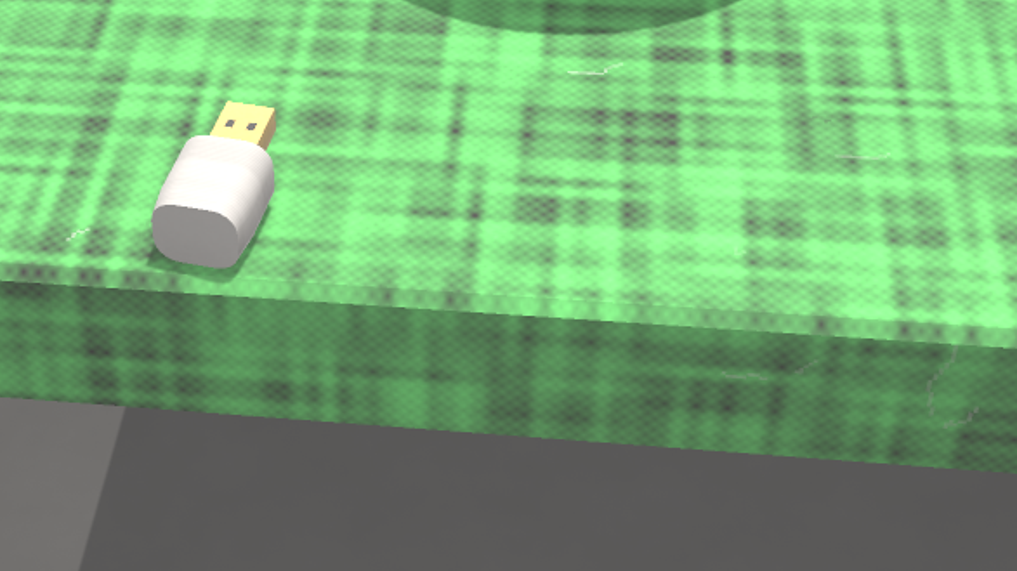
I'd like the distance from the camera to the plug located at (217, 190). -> ~29.9 centimetres.
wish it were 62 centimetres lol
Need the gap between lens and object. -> ~29.9 centimetres.
